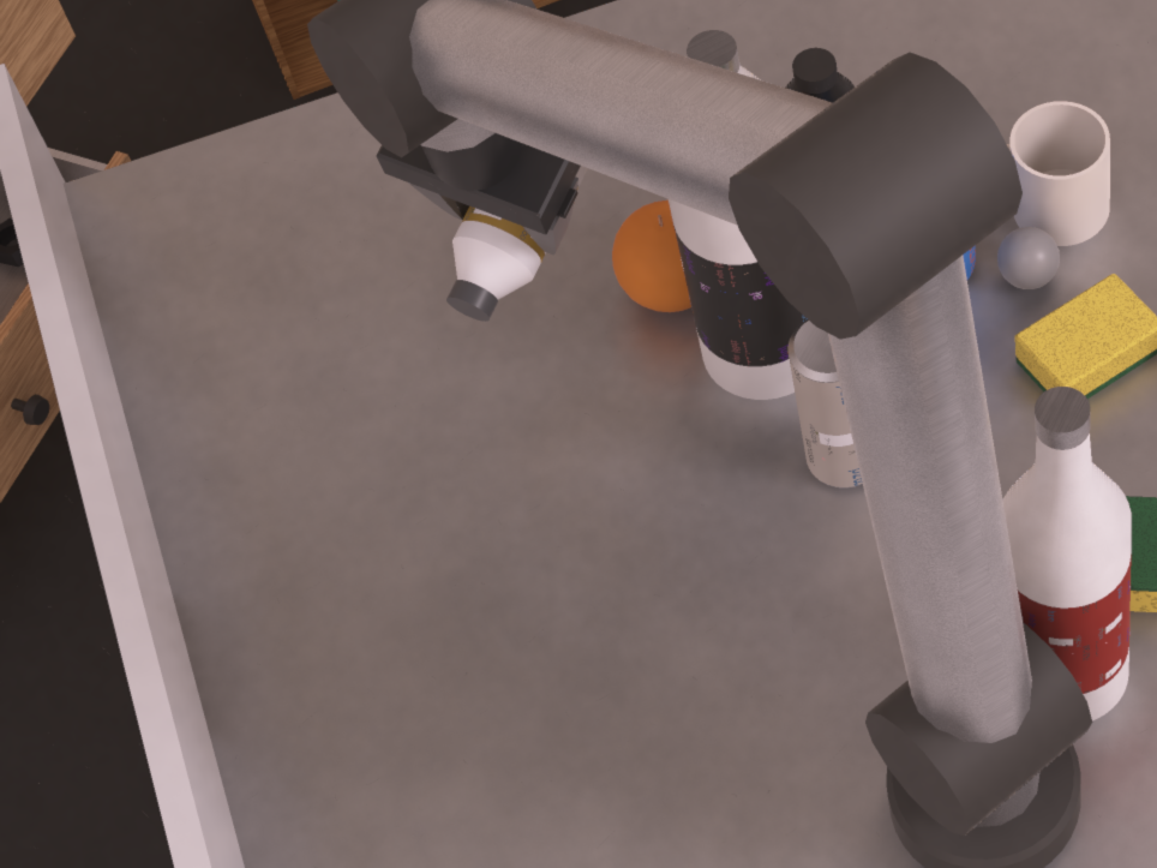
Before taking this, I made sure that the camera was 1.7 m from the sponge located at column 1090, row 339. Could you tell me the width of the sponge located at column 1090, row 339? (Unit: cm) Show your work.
Depth ~ 170.0 cm, as given
Endpoints: (1065, 304), (1114, 381)
Apparent size = sqrt((1114 - 1065)**2 + (381 - 304)**2) = 91 px
Focal length ~ 2720 px
Actual size = depth * apparent size / focal length = 170.0 * 91 / 2720 = 5.7 cm
